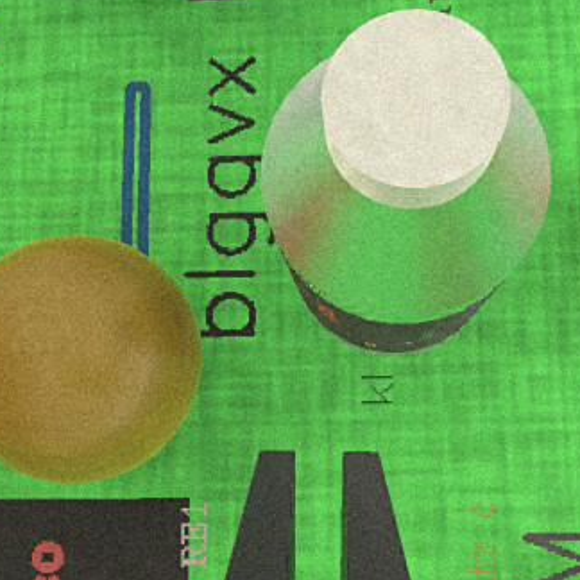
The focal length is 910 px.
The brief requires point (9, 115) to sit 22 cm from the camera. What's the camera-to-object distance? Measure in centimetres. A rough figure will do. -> 30 cm
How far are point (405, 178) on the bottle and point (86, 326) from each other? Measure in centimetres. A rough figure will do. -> 10 cm
